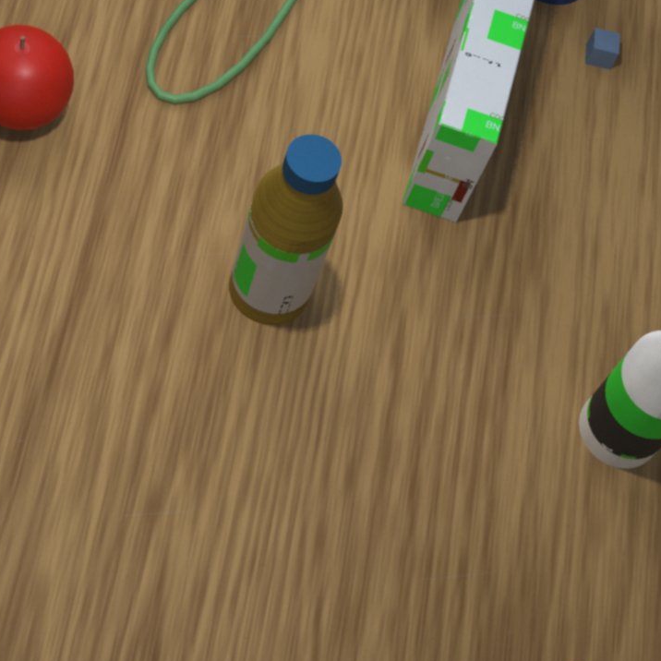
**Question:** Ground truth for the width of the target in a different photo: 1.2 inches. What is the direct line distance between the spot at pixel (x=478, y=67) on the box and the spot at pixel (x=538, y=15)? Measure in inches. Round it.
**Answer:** 7 inches

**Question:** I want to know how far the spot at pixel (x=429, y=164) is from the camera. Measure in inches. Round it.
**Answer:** 37 inches

